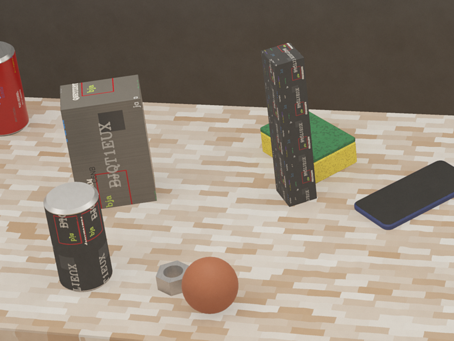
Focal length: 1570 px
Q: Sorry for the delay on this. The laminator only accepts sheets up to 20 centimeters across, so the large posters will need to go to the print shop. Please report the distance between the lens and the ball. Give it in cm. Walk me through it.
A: Real span ≈ 6.6 cm
Endpoints: (184, 272), (235, 298)
Span in pixels = √((235 - 184)² + (298 - 272)²) = 57 px
Depth = focal length · real span / span in pixels = 1570 · 6.6 / 57 = 181.8 cm
